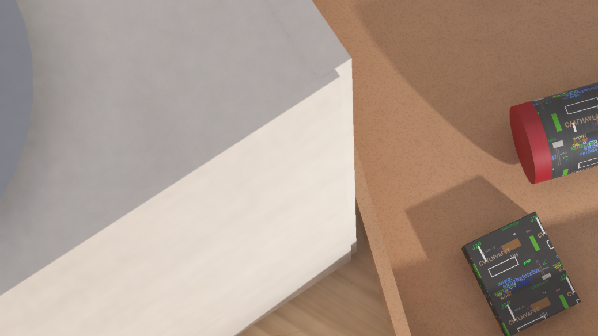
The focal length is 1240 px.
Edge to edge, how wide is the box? About 72 millimeters.
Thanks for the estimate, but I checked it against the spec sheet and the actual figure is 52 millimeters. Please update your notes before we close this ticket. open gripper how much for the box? It's 52 millimeters.
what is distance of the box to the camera Depth: 764 millimeters.
